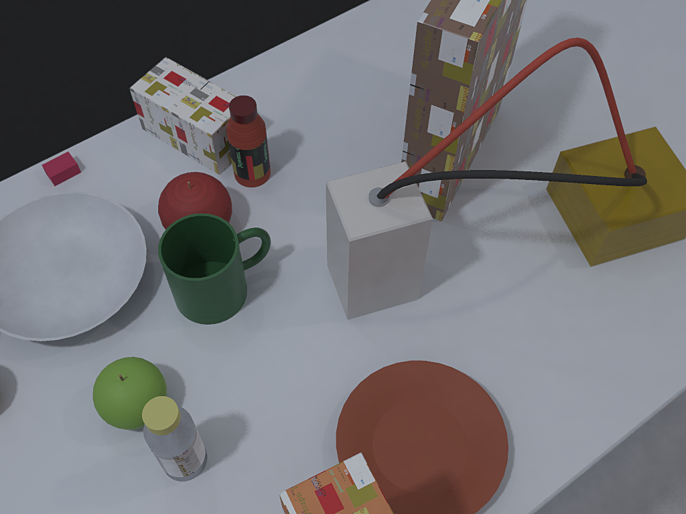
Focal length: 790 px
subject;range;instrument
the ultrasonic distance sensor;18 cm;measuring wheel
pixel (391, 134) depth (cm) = 98.5
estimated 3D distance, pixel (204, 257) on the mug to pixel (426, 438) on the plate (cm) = 31
